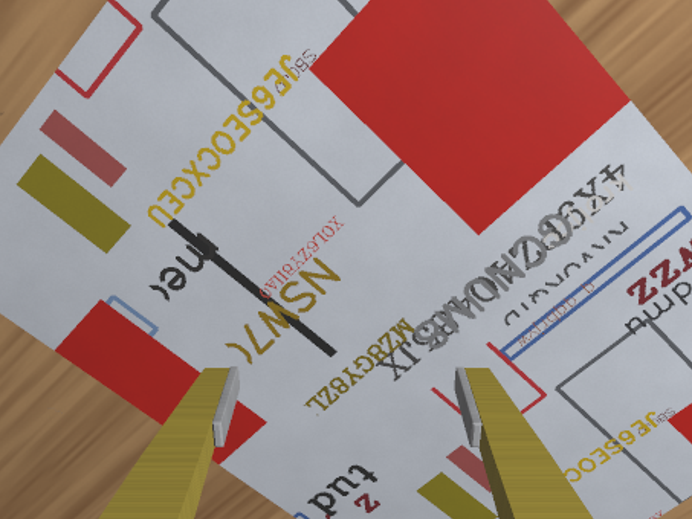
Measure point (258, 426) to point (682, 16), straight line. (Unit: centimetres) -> 20.9 cm
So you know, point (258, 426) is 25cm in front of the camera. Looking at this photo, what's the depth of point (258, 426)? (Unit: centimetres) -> 25 cm
